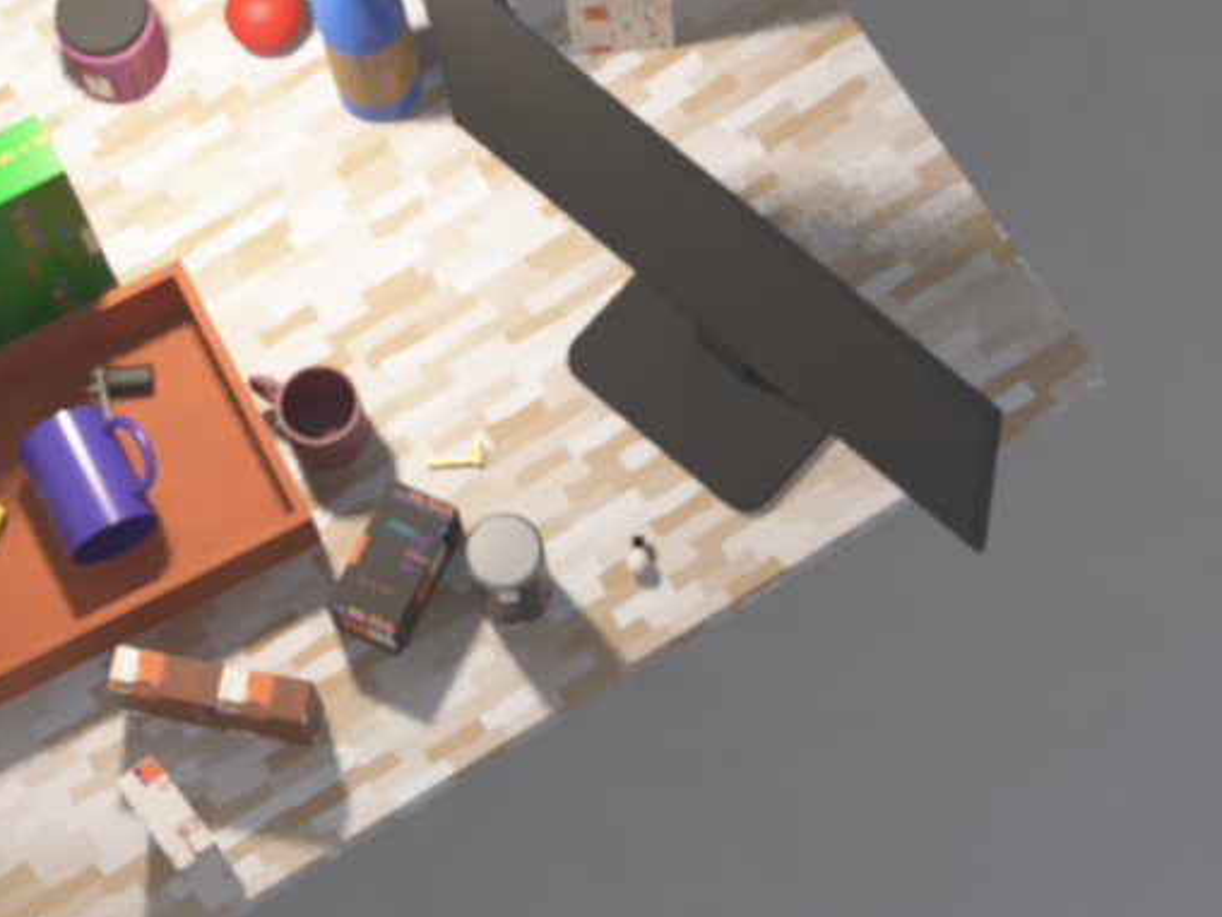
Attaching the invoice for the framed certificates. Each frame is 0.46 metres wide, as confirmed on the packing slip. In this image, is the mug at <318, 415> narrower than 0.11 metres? Yes
